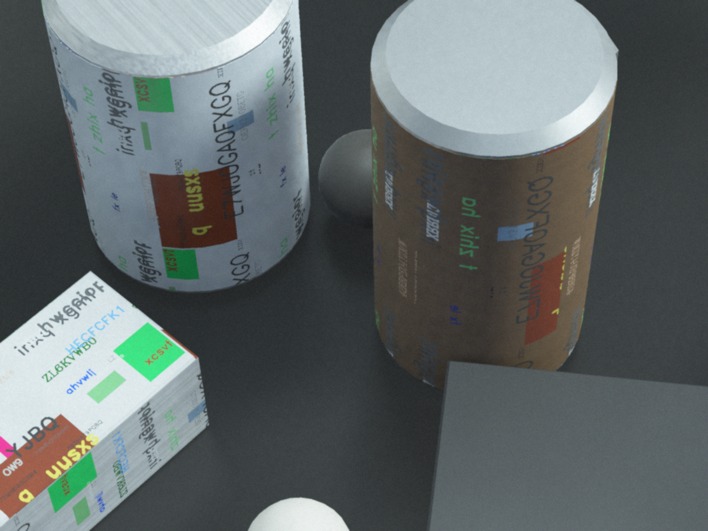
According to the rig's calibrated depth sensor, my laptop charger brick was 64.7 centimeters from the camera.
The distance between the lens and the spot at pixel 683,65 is 63.4 centimeters.
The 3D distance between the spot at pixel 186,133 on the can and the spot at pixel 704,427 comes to 17.2 centimeters.
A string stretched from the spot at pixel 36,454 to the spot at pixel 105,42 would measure 11.7 centimeters.
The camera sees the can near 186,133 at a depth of 51.1 centimeters.
